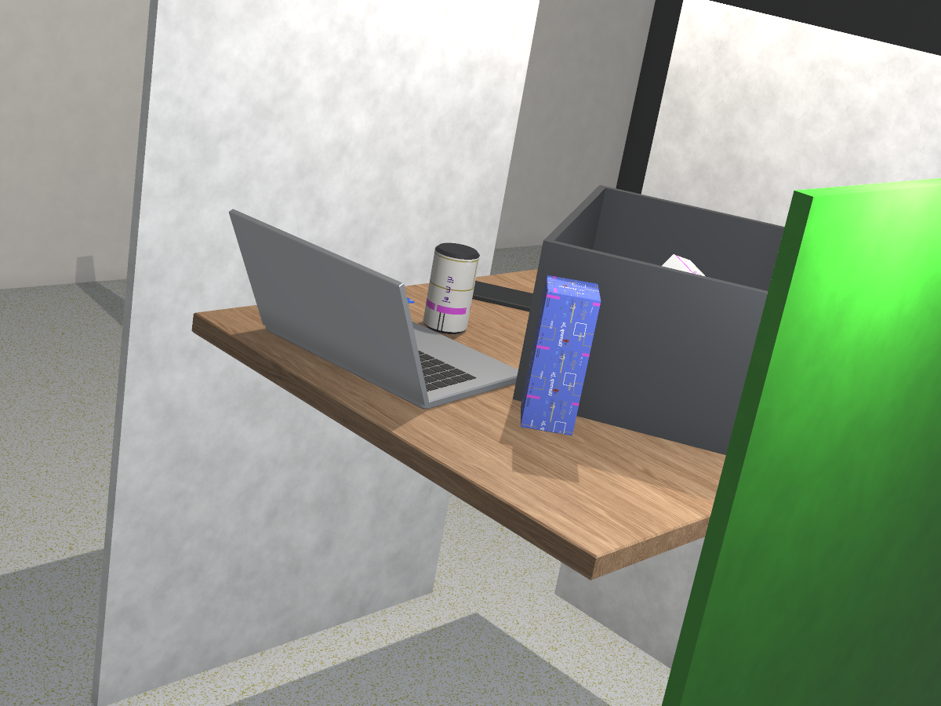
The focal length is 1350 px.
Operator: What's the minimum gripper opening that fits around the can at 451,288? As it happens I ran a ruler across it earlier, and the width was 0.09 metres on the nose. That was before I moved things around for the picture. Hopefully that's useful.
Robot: 0.09 metres
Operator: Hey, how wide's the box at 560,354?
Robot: 0.1 metres
